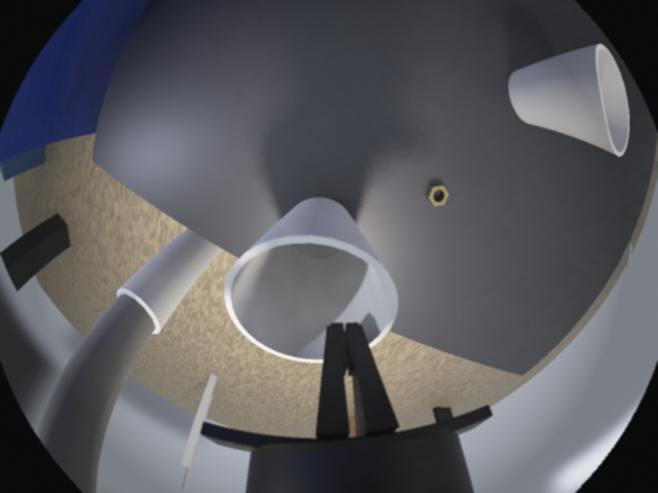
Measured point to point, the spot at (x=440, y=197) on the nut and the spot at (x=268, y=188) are 0.14 meters apart.
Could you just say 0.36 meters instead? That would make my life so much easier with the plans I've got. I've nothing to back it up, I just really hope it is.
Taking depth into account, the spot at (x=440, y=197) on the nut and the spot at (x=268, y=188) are 0.14 meters apart.
